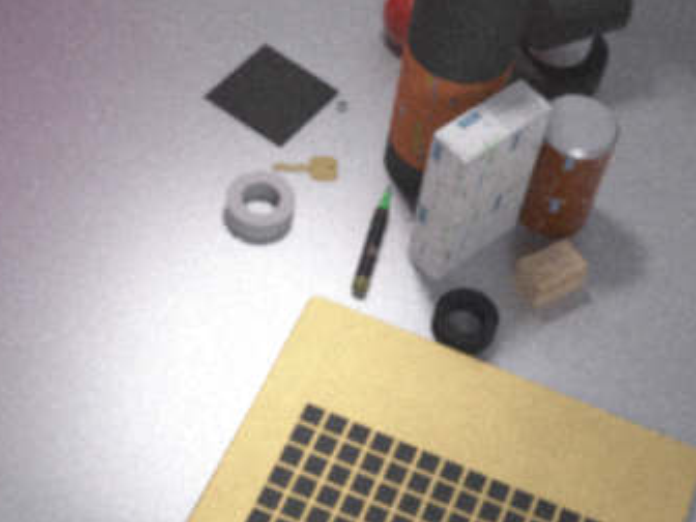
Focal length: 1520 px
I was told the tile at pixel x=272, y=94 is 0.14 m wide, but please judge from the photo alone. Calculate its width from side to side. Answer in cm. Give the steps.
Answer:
Depth ≈ 134.1 cm
Edges: (234, 70), (310, 119)
Size in pixels = √((310 - 234)² + (119 - 70)²) = 90 px
Real size = depth · size in pixels / focal length = 134.1 · 90 / 1520 = 7.9 cm
